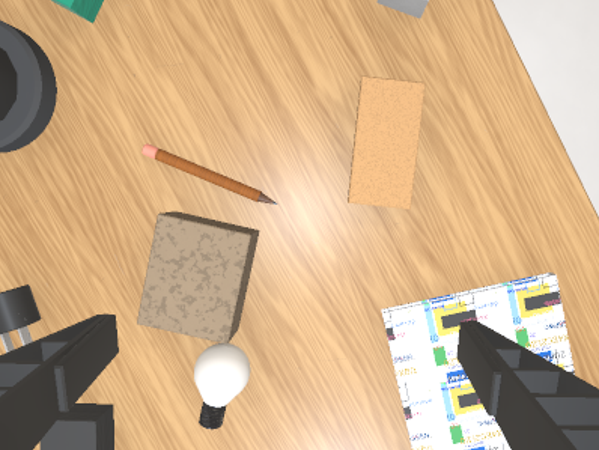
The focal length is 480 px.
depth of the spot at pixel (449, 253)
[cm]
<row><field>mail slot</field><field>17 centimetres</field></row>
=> about 34 cm
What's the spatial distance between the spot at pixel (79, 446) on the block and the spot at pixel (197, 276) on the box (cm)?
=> about 14.9 cm
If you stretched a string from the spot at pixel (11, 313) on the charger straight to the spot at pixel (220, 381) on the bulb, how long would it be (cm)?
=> about 14.9 cm
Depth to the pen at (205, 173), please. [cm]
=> about 34.2 cm
